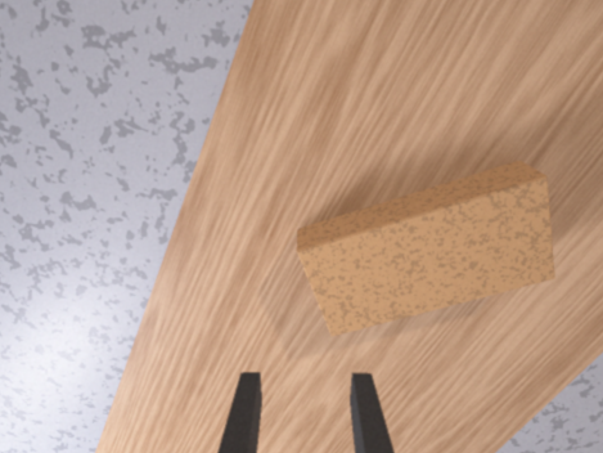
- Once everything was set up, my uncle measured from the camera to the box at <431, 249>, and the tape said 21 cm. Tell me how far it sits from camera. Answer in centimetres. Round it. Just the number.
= 21
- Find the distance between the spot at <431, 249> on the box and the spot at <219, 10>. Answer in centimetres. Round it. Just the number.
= 16
